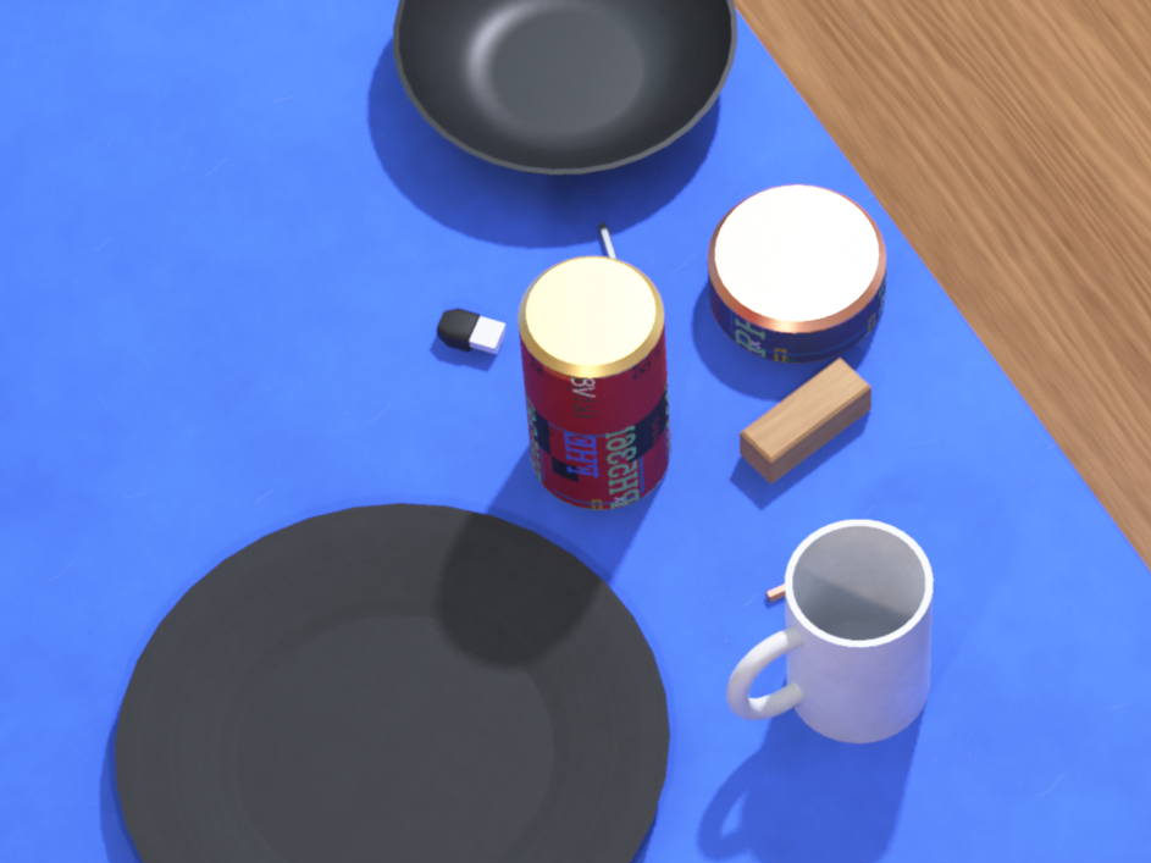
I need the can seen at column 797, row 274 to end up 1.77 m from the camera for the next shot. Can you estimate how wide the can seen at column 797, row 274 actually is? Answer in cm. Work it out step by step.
Depth ≈ 250.5 cm
Edge pixels: (708, 274), (885, 274)
Size in pixels = 885 - 708 = 177 px
Focal length ≈ 5300 px
Physical size = depth * size in pixels / focal length = 250.5 * 177 / 5300 = 8.4 cm
